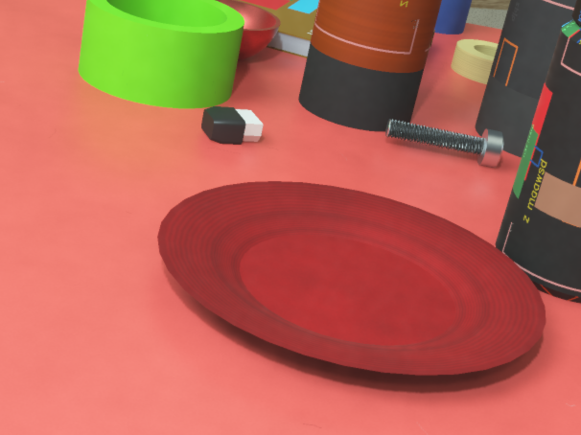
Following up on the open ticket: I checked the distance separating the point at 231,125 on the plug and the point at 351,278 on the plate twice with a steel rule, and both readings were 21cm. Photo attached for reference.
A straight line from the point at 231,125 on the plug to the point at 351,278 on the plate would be 21cm long.
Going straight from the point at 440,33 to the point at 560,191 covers 63.6cm.
